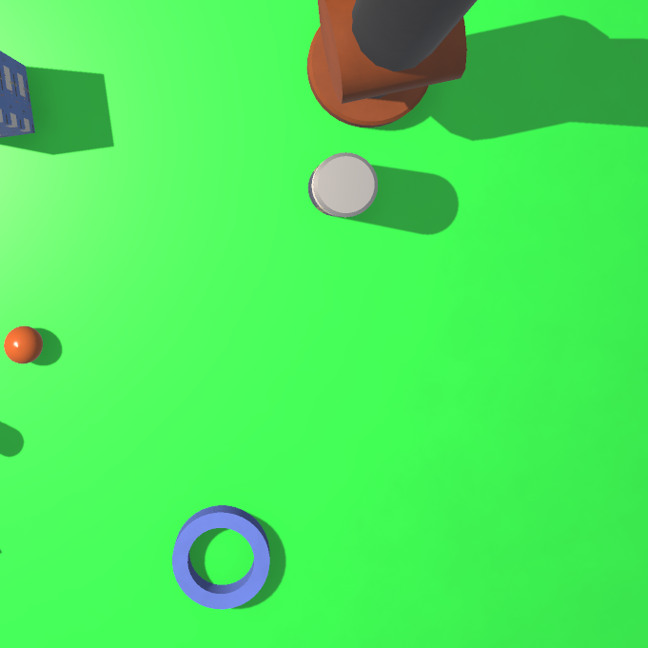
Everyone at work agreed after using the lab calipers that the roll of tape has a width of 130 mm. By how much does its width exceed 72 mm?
58 mm
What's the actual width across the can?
83 mm
